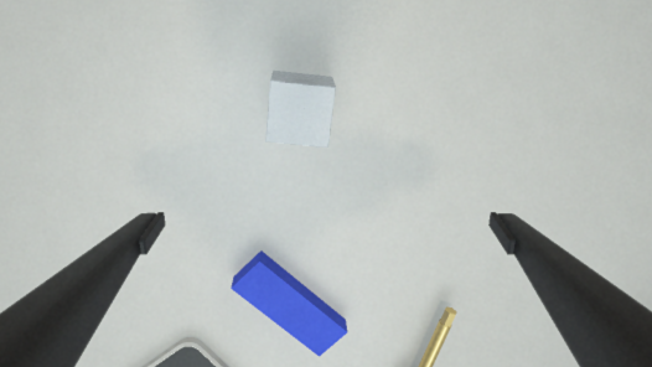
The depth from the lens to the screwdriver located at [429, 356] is 32.5 cm.
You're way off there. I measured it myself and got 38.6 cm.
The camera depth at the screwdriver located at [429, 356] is 38.6 cm.
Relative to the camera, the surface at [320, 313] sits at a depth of 36.9 cm.
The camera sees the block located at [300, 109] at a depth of 28.9 cm.
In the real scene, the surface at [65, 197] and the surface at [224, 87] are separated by 13.8 cm, point to point.
